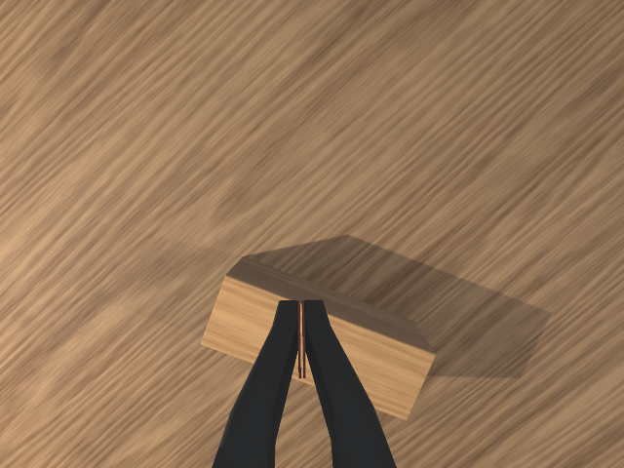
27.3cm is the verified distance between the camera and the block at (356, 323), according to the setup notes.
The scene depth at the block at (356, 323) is 27.3cm.
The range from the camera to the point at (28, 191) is 32.7cm.
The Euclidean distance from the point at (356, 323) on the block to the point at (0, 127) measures 29.7cm.
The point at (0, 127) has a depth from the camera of 32.1cm.
